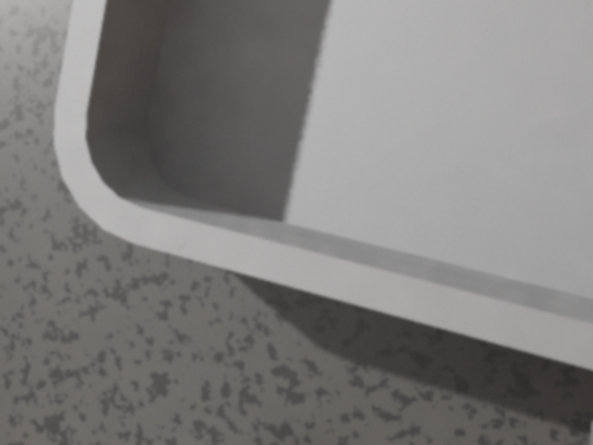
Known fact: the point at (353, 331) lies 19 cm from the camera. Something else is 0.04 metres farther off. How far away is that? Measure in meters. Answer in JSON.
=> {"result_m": 0.23}
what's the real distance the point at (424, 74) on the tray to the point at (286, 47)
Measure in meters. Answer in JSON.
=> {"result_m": 0.032}
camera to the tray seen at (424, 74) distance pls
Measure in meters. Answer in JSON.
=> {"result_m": 0.179}
